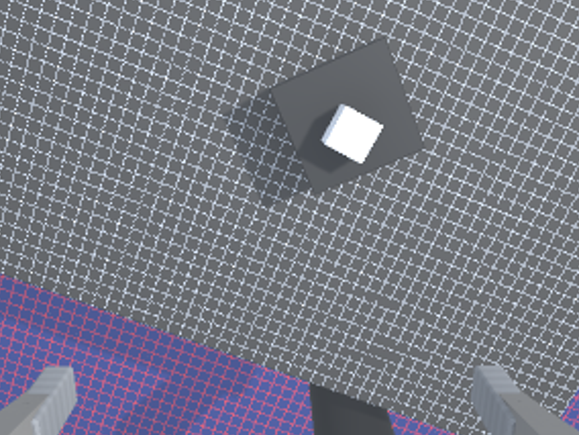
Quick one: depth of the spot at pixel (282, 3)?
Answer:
About 37.8 cm.
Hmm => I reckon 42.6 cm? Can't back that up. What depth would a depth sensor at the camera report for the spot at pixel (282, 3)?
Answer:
About 37.8 cm.
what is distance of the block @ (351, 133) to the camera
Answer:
About 32.3 cm.
